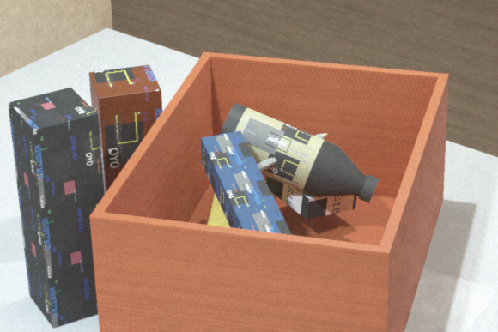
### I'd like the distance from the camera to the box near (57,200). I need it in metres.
1.51 meters

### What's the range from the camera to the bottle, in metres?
1.64 meters

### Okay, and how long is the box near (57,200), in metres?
0.25 meters

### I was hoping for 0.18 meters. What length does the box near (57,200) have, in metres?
0.25 meters

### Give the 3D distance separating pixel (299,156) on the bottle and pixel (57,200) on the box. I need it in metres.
0.29 meters

